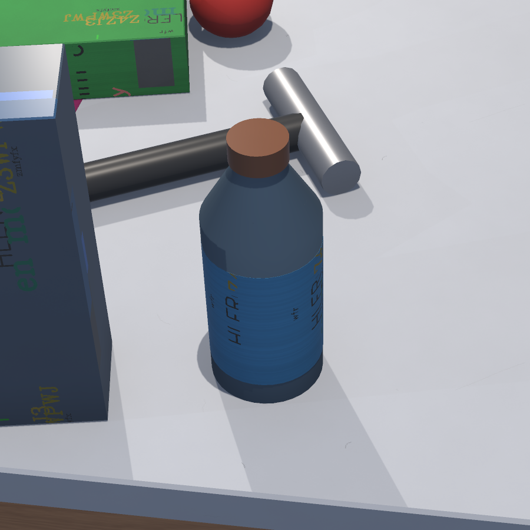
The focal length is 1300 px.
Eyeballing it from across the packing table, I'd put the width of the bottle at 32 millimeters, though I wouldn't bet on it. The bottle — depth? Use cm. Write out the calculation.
Real size ≈ 6.0 cm
Edges: (202, 260), (323, 260)
Size in the image = 323 - 202 = 121 px
Depth = focal length × real size / size in the image = 1300 × 6.0 / 121 = 64.5 cm
